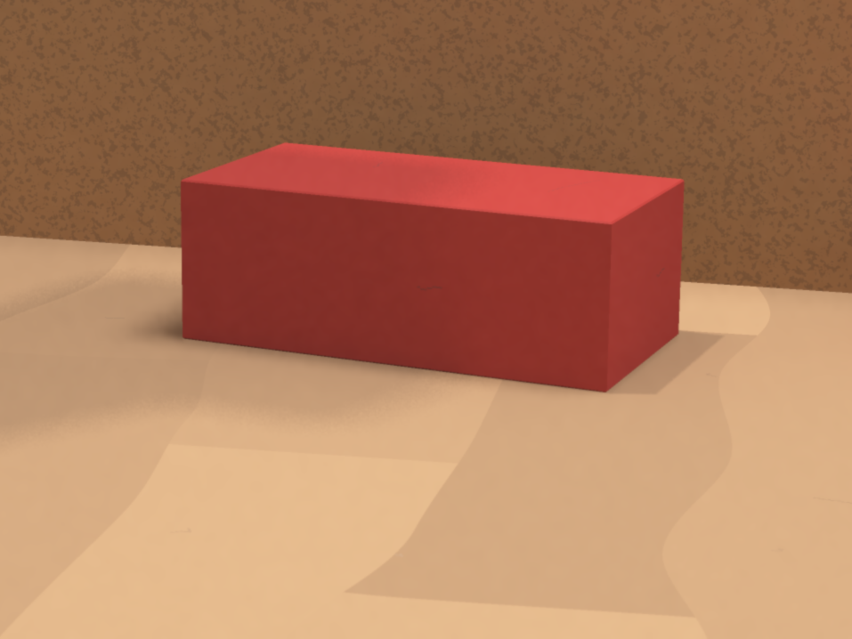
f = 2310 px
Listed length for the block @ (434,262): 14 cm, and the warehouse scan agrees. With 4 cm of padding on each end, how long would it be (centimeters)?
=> 22 cm
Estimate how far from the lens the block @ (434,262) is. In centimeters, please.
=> 61.5 cm
